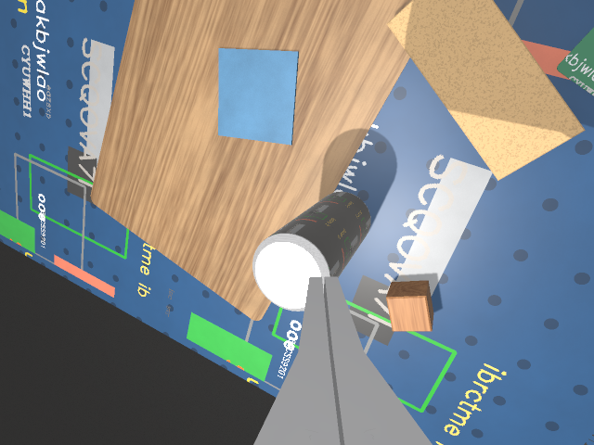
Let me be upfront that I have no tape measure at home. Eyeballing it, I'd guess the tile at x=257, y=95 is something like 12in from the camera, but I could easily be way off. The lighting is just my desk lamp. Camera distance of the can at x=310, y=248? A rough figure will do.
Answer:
9in
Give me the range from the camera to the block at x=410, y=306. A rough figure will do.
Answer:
12in
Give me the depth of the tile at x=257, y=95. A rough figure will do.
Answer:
14in
